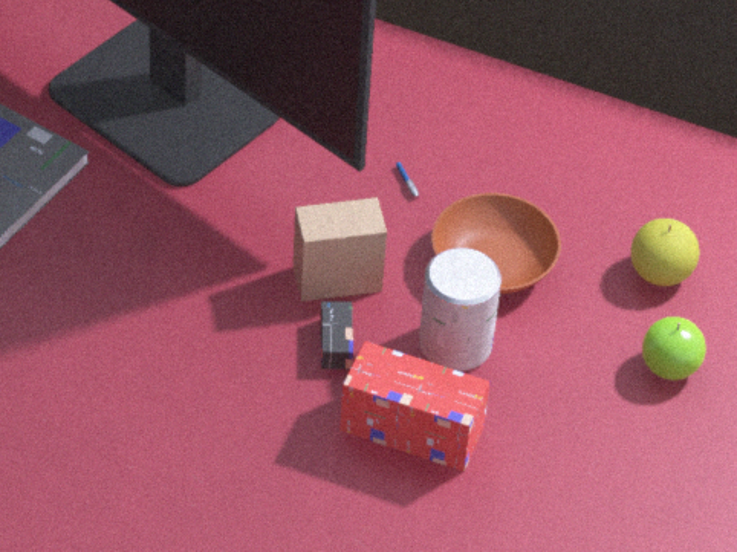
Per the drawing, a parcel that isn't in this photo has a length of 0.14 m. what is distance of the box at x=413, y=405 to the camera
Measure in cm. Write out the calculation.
Real size ≈ 14.0 cm
Endpoints: (344, 382), (481, 428)
Size in the image = √((481 - 344)² + (428 - 382)²) = 145 px
Focal length ≈ 2600 px
Distance from the camera = focal length · real size / size in the image = 2600 · 14.0 / 145 = 251.0 cm
